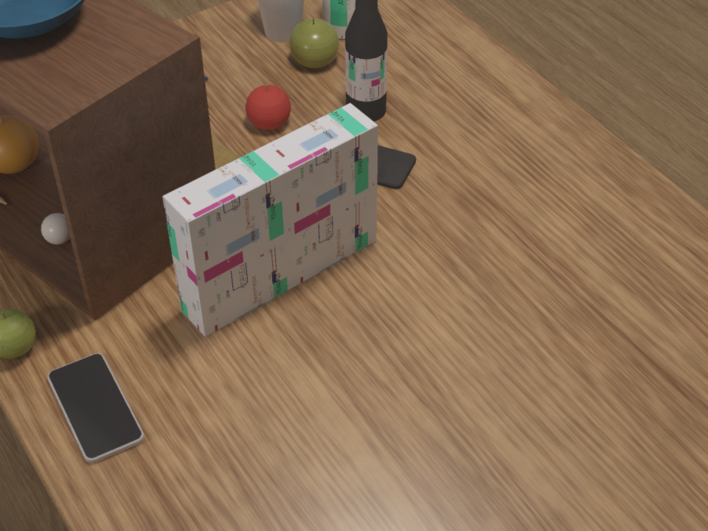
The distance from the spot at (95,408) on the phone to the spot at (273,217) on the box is 0.31 m.
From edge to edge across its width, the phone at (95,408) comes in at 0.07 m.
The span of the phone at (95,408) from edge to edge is 0.07 m.
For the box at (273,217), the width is 0.28 m.
